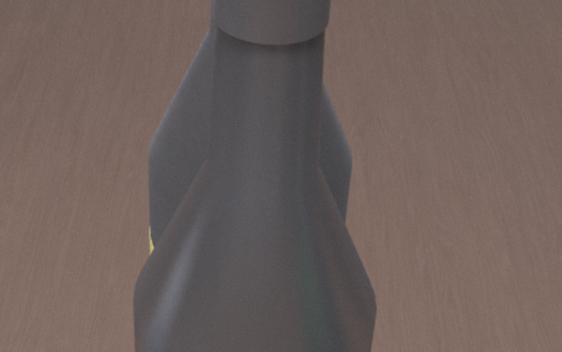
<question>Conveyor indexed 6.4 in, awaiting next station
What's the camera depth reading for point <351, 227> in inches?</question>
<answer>70.9 in</answer>
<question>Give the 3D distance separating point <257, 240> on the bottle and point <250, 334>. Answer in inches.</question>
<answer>1.1 in</answer>
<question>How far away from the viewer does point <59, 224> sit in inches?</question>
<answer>69.3 in</answer>
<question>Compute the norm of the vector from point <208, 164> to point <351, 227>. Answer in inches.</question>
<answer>59.5 in</answer>
